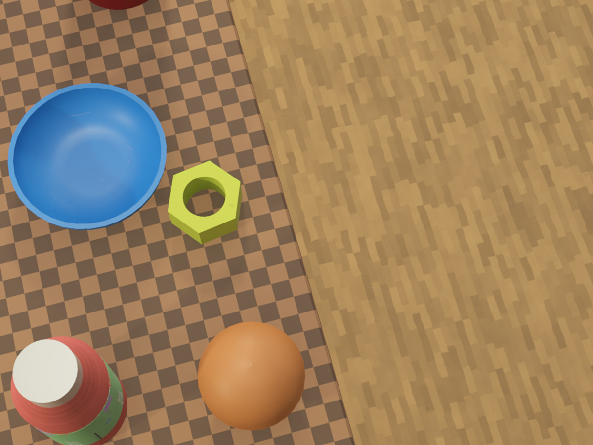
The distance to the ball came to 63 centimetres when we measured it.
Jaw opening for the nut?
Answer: 5.1 centimetres.
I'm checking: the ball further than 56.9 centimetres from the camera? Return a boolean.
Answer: True
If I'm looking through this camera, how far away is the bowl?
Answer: 74.4 centimetres.
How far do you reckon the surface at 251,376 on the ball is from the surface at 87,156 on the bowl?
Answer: 21.4 centimetres.
